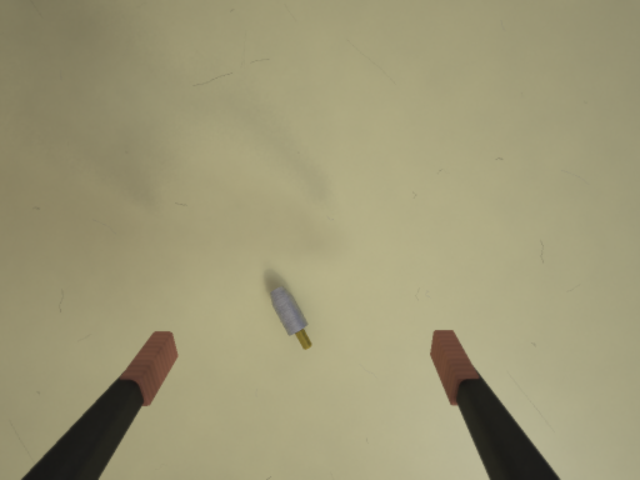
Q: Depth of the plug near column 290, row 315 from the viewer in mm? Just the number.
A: 171
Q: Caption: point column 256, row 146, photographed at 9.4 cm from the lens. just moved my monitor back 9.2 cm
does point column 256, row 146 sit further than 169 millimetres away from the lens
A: No.
